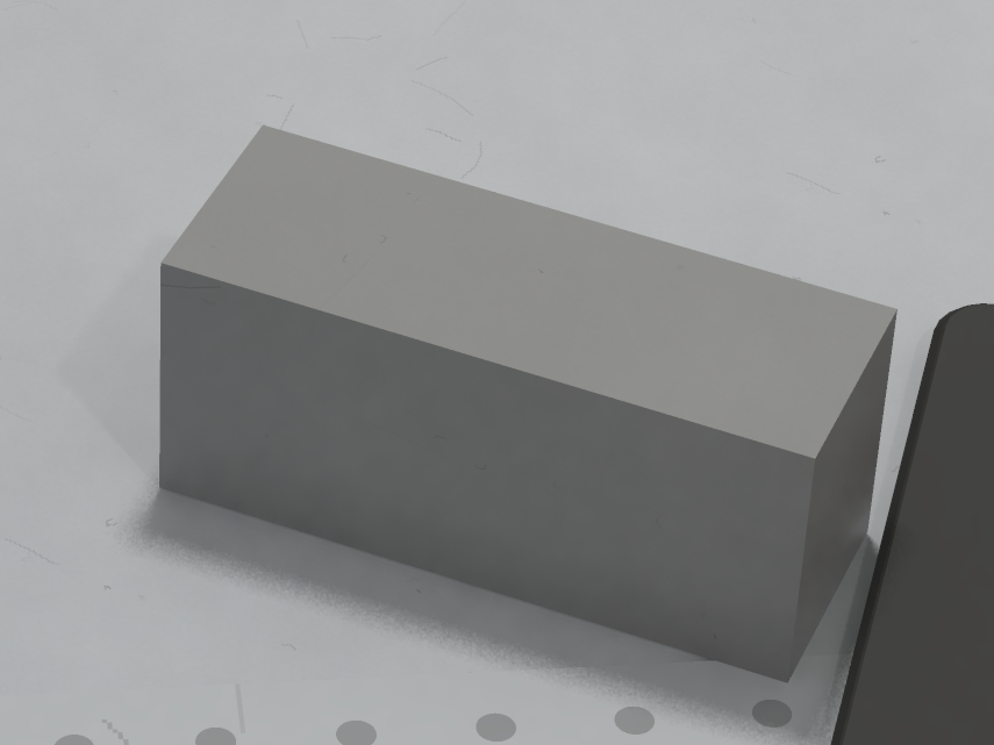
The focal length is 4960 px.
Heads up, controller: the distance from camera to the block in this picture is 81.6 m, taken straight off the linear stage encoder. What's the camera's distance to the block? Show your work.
81.6 m can't be right, so I'll go by the picture.
Physical size: about 6.3 cm
Edges: (460, 580), (567, 214)
Size in the image = sqrt((567 - 460)^2 + (580 - 214)^2) = 381 px
Depth = focal length * physical size / size in the image = 4960 * 6.3 / 381 = 82.0 cm
